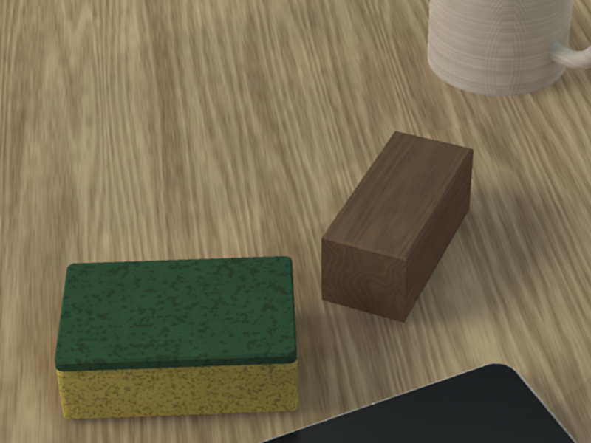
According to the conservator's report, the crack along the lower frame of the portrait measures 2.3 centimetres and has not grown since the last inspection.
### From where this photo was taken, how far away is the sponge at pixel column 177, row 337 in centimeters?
I'd estimate 60.7 centimetres.

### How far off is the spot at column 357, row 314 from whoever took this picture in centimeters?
Roughly 66.8 centimetres from the viewpoint.

